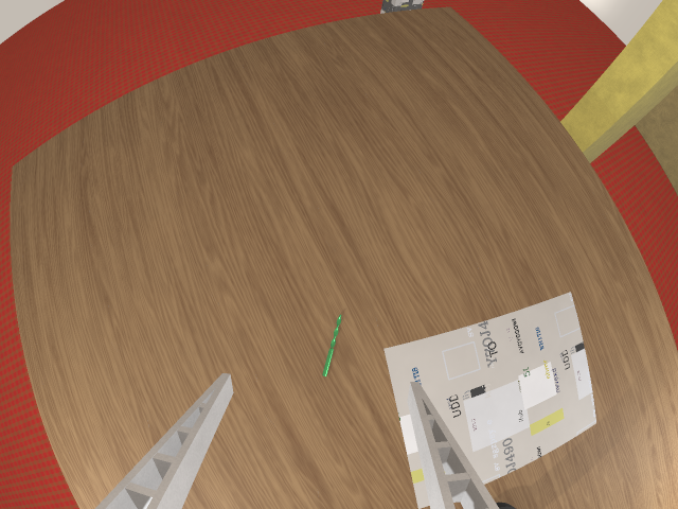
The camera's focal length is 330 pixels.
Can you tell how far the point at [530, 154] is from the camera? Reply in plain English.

The depth is 47.7 cm.

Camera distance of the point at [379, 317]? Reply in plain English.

It's about 38.1 cm away.

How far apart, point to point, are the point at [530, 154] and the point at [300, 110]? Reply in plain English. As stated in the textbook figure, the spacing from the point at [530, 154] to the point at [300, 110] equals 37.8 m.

Roughly 37.8 cm. The 37.8 m figure must have the wrong number or unit.

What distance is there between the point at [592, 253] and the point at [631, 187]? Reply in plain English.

Just about 211.3 cm.

